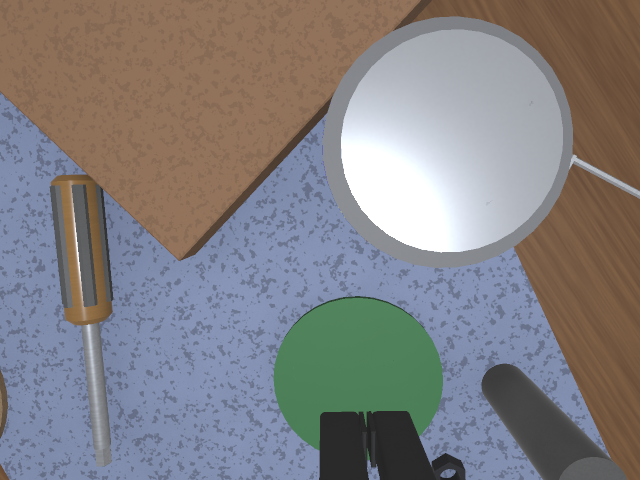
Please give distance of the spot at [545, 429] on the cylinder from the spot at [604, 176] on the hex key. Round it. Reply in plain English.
Roughly 13 centimeters in a straight line.
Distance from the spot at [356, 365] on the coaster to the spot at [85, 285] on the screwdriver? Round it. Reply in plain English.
It's about 14 centimeters.
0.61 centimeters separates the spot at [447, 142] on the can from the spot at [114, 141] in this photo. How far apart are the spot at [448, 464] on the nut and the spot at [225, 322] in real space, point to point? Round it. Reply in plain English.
roughly 14 centimeters
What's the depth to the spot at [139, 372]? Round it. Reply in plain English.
Depth: 24 centimeters.
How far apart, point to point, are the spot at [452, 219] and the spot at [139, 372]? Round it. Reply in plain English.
That's roughly 21 centimeters.
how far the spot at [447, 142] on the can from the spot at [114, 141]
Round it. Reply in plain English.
0.61 centimeters can't be right. It looks like about 17 centimeters.
